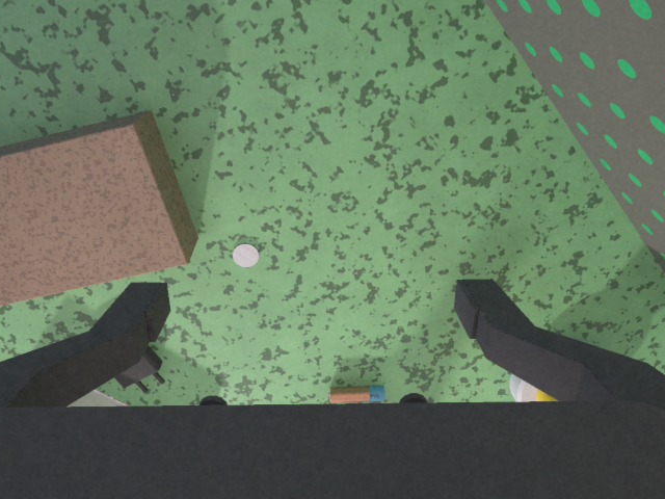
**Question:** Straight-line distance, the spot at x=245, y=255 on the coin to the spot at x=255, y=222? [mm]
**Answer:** 28 millimetres

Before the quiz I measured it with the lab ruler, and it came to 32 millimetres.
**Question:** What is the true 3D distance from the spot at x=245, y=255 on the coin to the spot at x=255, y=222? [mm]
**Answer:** 32 millimetres

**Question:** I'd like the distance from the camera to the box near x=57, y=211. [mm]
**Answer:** 370 millimetres

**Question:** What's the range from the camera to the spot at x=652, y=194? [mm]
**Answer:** 366 millimetres

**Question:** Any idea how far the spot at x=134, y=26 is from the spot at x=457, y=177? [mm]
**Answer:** 281 millimetres

